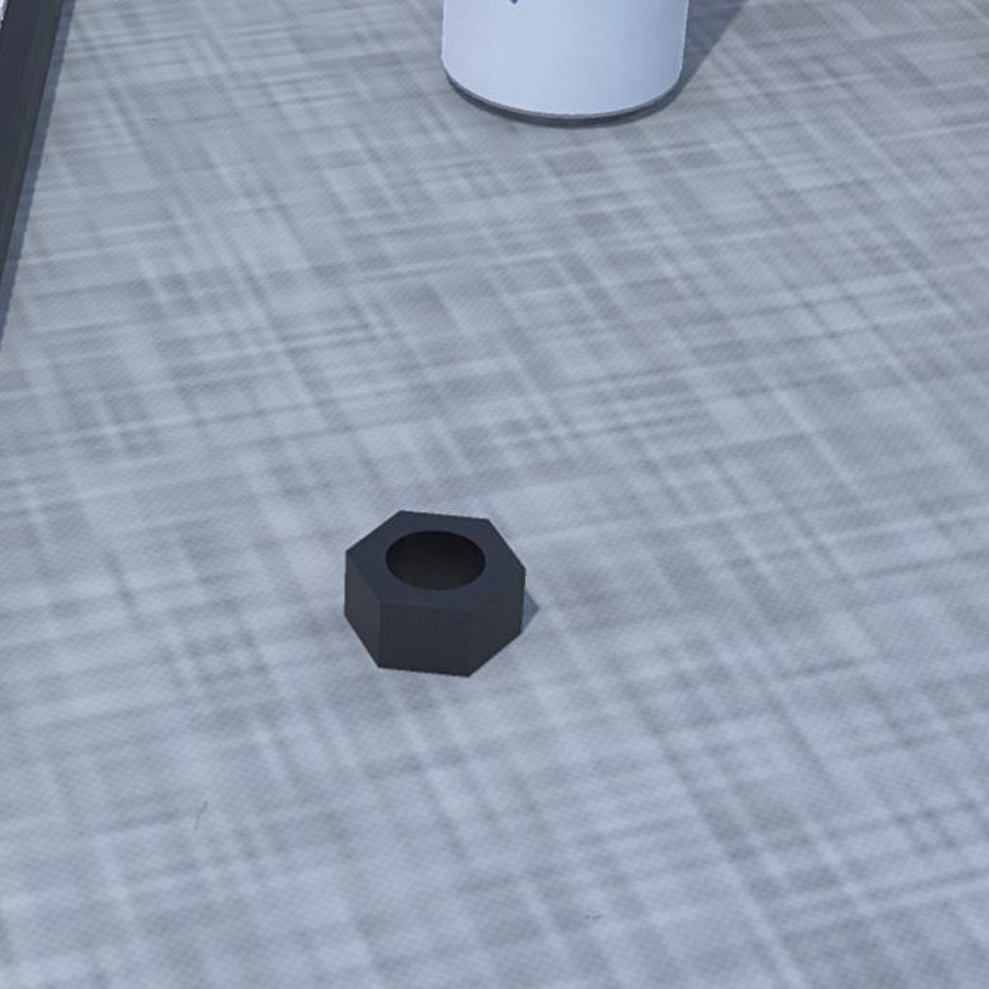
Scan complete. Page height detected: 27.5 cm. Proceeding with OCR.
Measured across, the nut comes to 2.9 cm.
